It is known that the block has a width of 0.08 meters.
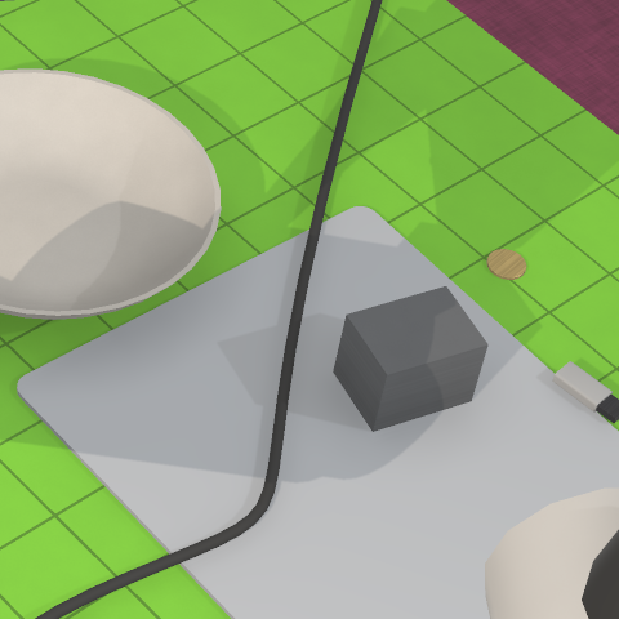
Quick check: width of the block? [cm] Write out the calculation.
Physical size ≈ 8.0 cm (from the question)
Answer: 8.0 cm
